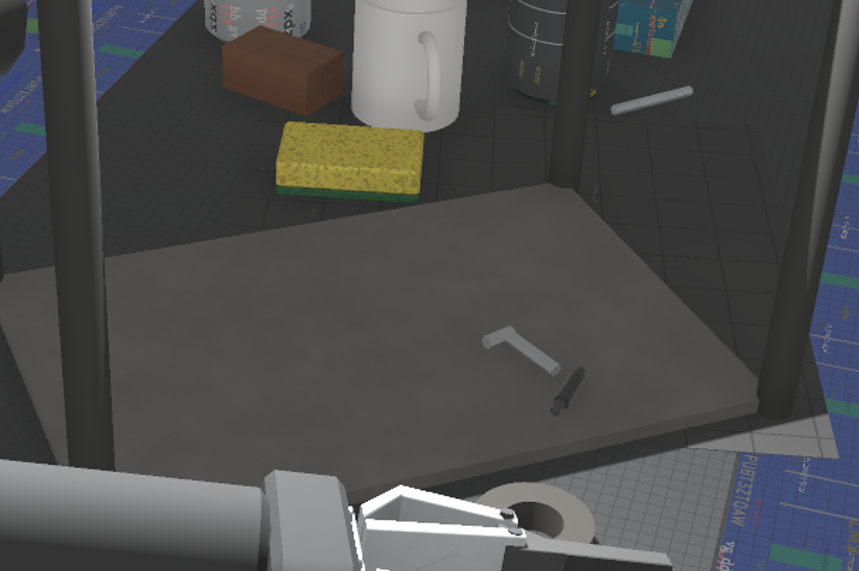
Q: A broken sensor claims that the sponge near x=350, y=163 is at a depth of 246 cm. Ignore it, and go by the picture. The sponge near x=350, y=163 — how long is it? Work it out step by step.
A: Distance ~ 120.1 cm
Opposite edges: (278, 157), (420, 167)
Span in the image = sqrt((420 - 278)**2 + (167 - 157)**2) = 142 px
Focal length ~ 1780 px
Physical span = distance * span in the image / focal length = 120.1 * 142 / 1780 = 9.6 cm
